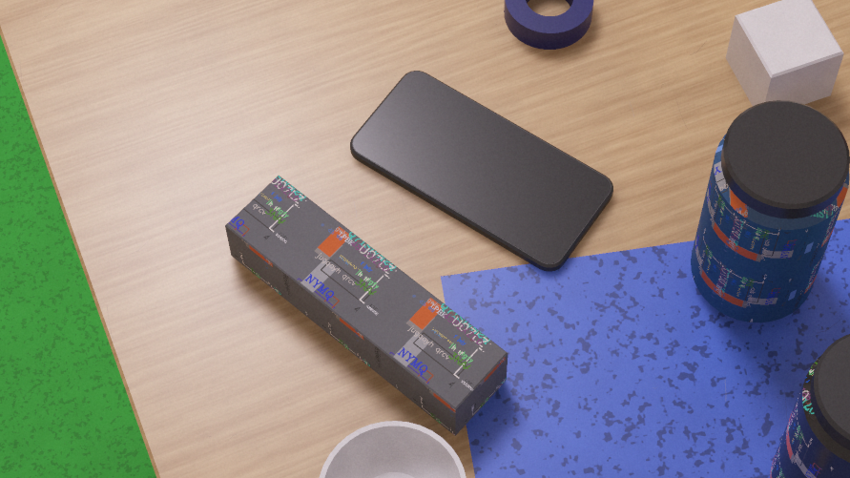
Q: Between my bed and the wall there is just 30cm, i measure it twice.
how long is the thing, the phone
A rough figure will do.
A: about 16cm
